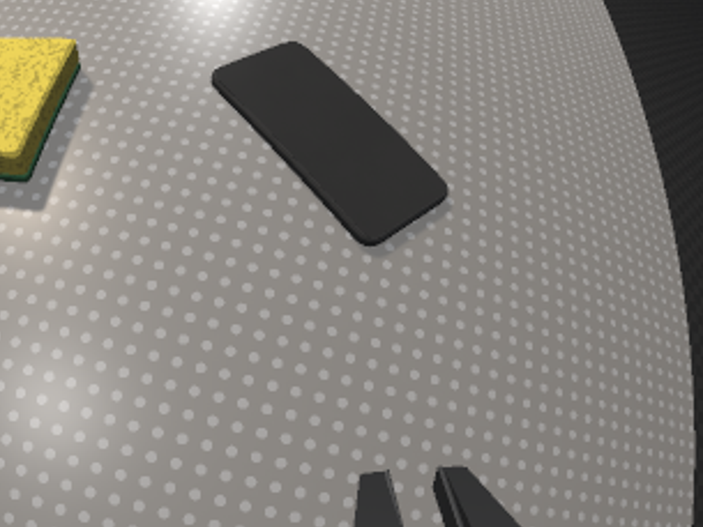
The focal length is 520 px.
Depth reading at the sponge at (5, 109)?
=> 22.2cm
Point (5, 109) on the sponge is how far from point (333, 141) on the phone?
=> 17.8cm
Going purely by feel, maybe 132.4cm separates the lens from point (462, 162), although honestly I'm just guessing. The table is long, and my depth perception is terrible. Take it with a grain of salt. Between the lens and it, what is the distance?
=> 31.7cm
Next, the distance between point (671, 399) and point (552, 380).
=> 10.4cm
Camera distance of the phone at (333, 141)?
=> 28.5cm
